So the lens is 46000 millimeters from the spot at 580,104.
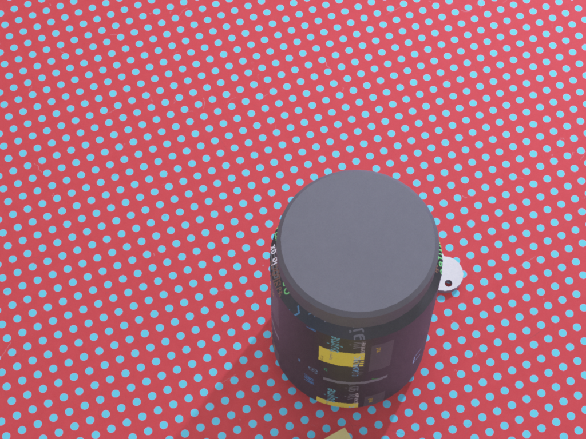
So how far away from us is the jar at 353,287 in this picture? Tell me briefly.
Maybe 637 millimeters.

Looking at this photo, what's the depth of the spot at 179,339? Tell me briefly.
That's 755 millimeters.

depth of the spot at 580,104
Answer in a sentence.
About 814 millimeters, going by the photo. Is 46000 millimeters a typo?

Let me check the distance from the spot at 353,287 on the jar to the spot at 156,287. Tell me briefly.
Close to 162 millimeters.

